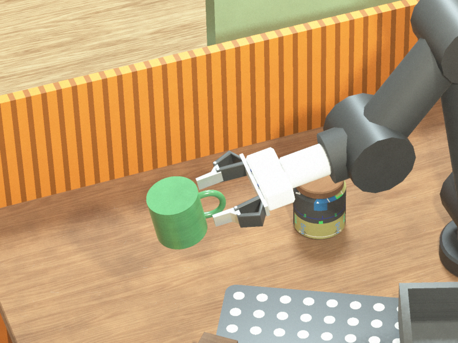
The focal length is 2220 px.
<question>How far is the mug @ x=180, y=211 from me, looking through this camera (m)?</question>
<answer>Approx. 3.28 meters</answer>
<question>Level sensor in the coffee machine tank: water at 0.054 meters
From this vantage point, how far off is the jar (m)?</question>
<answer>Approx. 3.63 meters</answer>
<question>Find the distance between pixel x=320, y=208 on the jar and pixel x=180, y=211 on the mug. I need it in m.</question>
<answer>Approx. 0.4 meters</answer>
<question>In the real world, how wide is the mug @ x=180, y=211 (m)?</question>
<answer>Approx. 0.11 meters</answer>
